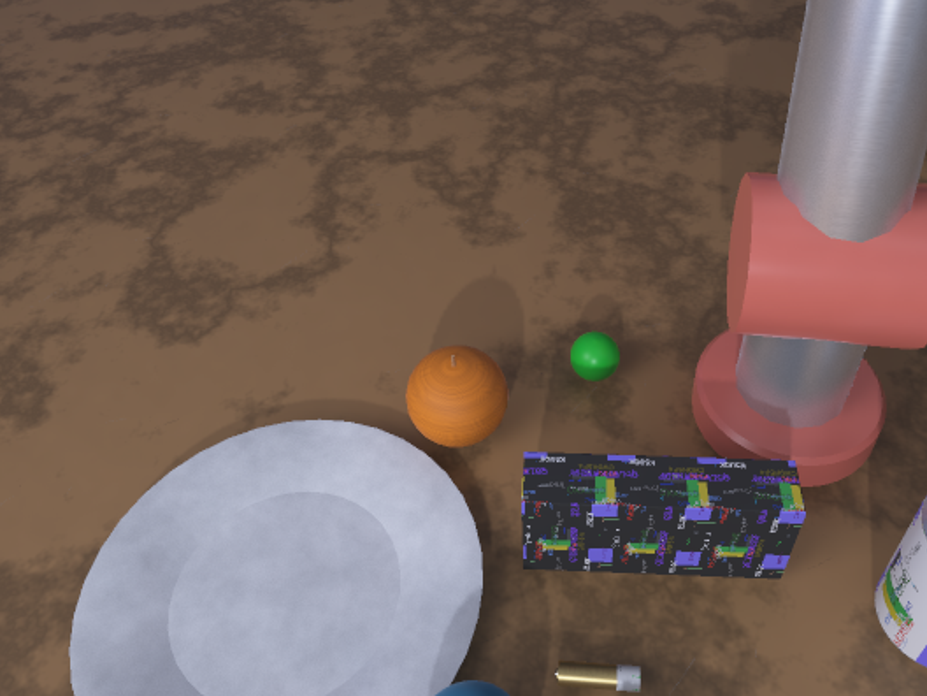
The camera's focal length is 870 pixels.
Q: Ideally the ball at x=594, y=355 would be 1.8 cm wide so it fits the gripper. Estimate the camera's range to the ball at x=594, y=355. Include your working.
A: Physical span ~ 3.7 cm
Edges: (571, 356), (618, 356)
Apparent span = 618 - 571 = 47 px
Distance from the camera = focal length * physical span / apparent span = 870 * 3.7 / 47 = 68.5 cm
